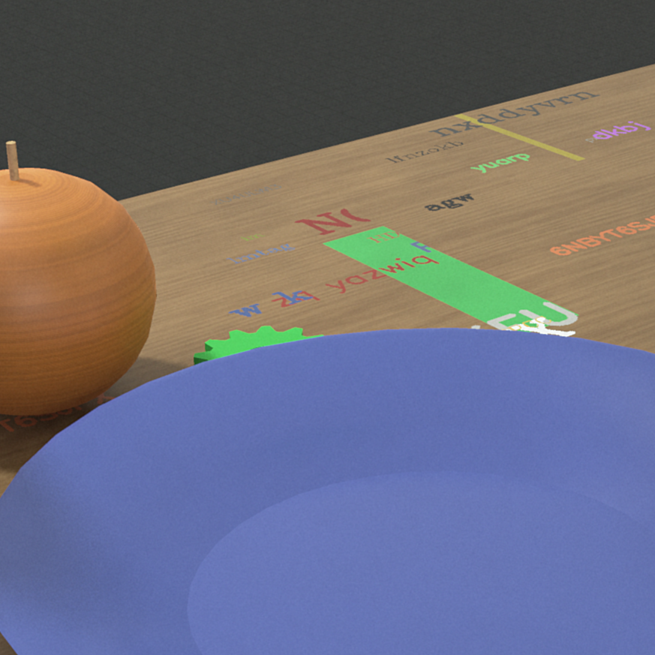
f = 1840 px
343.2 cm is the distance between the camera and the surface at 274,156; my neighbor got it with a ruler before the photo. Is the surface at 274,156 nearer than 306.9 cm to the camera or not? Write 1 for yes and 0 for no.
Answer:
0
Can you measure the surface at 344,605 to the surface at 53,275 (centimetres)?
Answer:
16.1
